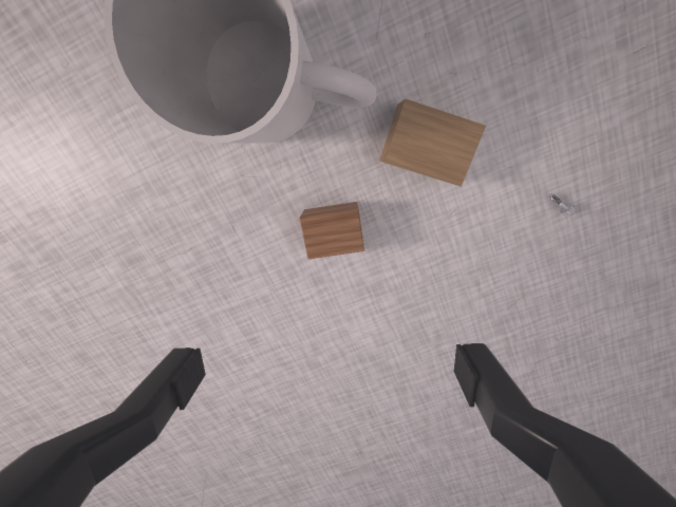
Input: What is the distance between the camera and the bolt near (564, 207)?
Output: 0.234 metres, roughly.
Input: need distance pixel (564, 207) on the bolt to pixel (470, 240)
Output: Estimated: 0.07 metres.
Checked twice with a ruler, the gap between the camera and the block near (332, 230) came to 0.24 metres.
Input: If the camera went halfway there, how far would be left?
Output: That would be 0.12 metres.
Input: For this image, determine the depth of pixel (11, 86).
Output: The depth is 0.243 metres.
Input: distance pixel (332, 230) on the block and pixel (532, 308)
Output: Straight line: 0.207 metres.
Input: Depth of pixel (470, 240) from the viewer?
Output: It's 0.275 metres away.
